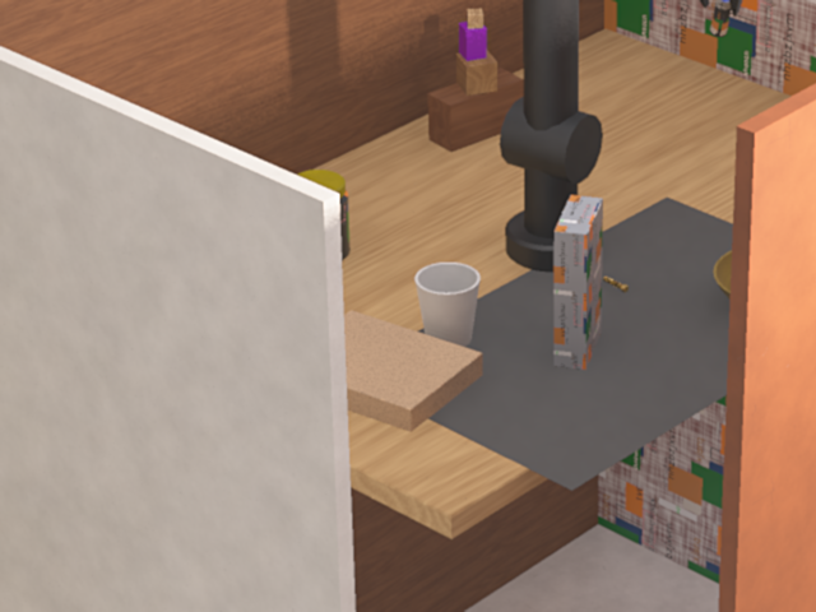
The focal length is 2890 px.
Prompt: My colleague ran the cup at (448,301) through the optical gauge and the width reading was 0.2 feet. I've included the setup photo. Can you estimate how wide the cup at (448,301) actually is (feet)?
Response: 0.2 feet

